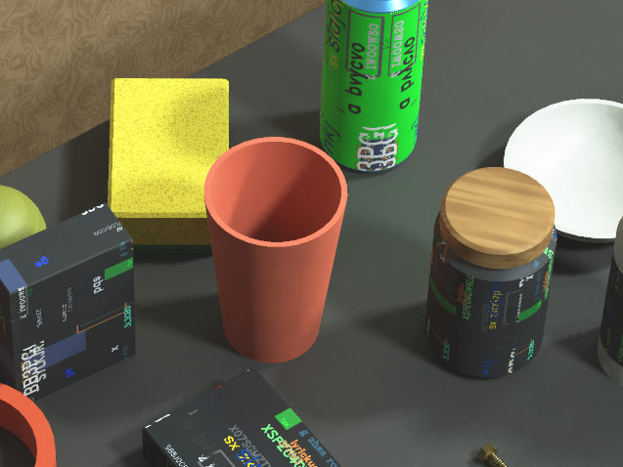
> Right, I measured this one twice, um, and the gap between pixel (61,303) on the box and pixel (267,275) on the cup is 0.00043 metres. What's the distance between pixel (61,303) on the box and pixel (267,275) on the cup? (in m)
Roughly 0.1 metres. The 0.00043 metres figure must have the wrong number or unit.
